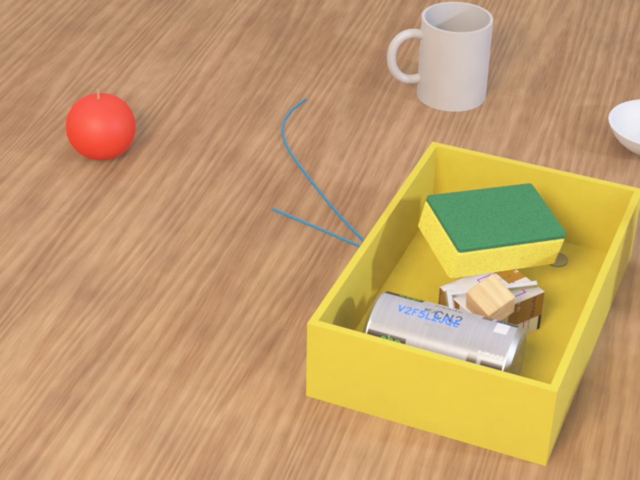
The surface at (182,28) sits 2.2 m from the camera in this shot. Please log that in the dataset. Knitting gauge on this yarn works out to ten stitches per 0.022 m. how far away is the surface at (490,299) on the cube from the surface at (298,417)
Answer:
approximately 0.24 m
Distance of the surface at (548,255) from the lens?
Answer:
approximately 1.6 m
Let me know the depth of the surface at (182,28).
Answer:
2.2 m
